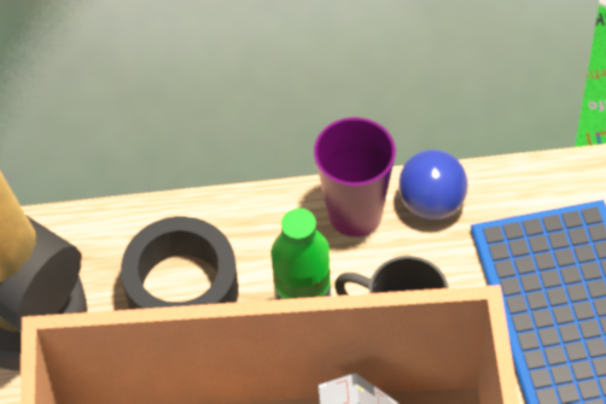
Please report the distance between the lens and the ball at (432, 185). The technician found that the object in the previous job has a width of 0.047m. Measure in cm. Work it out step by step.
Physical size ≈ 6.4 cm
Edge pixels: (398, 184), (467, 184)
Size in the image = 467 - 398 = 69 px
Focal length ≈ 1740 px
Distance from the camera = focal length · physical size / size in the image = 1740 · 6.4 / 69 = 161.4 cm
